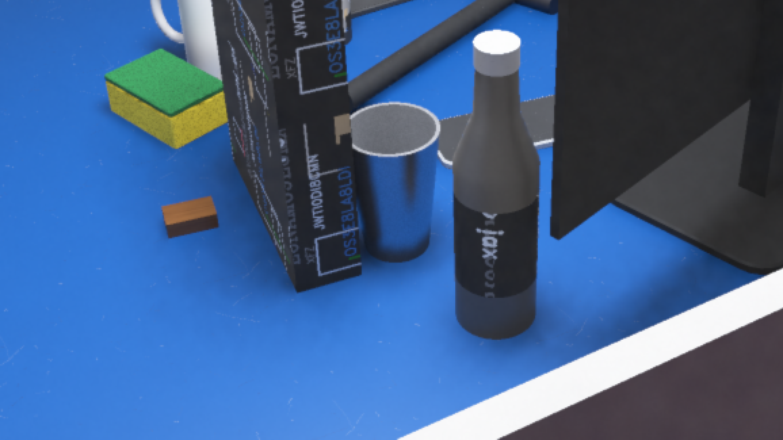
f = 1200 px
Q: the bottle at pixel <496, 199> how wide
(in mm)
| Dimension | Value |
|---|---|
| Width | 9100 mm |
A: That 9100 mm doesn't fit this picture. I'd estimate 58 mm.
